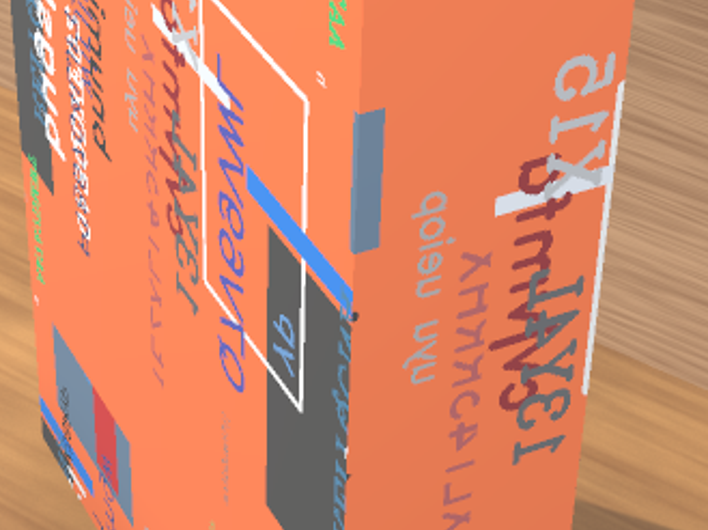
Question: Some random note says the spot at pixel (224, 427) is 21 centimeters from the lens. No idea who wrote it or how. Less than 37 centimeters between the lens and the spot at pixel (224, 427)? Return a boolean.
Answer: False

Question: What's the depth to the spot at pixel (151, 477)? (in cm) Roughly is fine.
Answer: About 55 centimeters from the camera.

